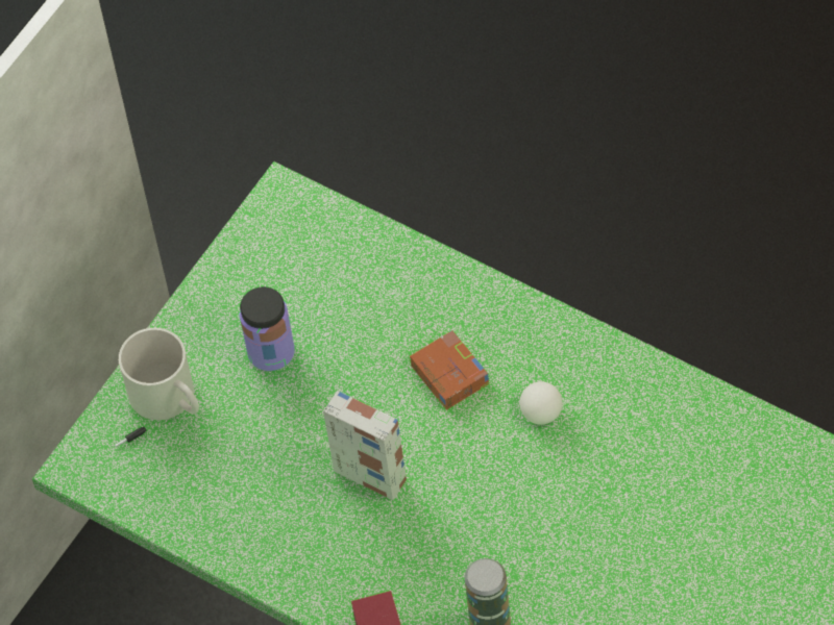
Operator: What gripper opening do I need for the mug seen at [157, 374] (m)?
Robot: 0.09 m
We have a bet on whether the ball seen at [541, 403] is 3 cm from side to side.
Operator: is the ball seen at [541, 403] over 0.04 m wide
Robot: yes
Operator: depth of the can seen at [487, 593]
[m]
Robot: 4.3 m
